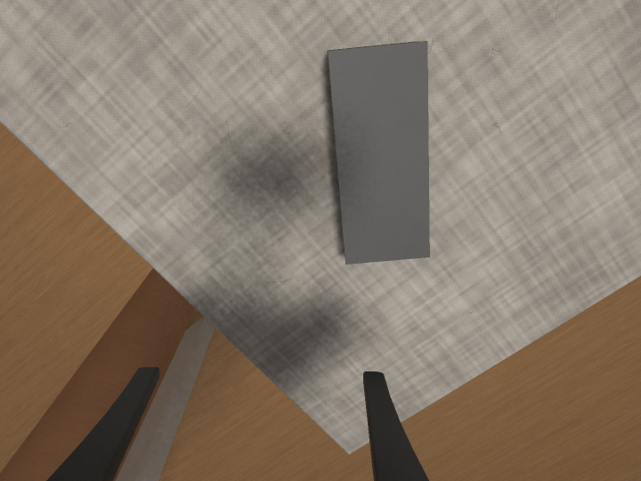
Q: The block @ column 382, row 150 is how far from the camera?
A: 234 millimeters
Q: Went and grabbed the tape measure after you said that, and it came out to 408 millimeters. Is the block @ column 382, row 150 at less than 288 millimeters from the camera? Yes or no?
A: no
